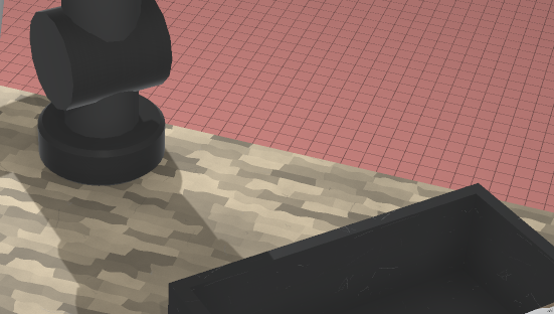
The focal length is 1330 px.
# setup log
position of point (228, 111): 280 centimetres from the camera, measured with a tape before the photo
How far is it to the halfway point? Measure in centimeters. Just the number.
140
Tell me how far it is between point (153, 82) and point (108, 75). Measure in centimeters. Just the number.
5
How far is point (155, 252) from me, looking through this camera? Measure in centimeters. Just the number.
102.8
